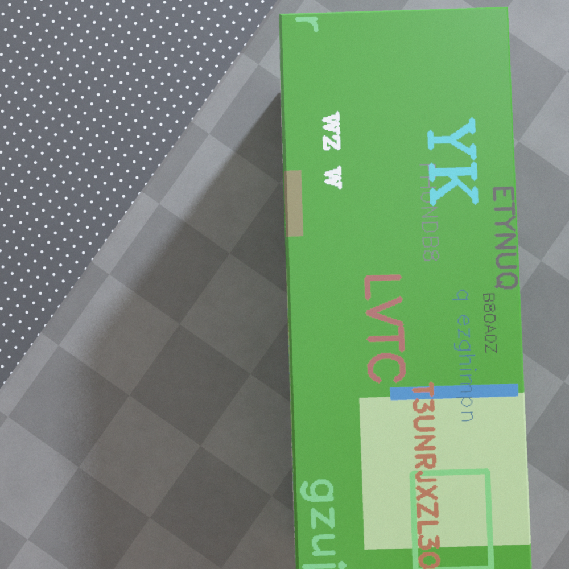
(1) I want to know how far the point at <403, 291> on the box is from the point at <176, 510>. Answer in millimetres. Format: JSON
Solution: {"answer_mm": 140}
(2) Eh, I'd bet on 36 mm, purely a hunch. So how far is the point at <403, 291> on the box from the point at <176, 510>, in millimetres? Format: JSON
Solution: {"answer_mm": 140}
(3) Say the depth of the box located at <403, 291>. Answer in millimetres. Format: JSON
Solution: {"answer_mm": 188}
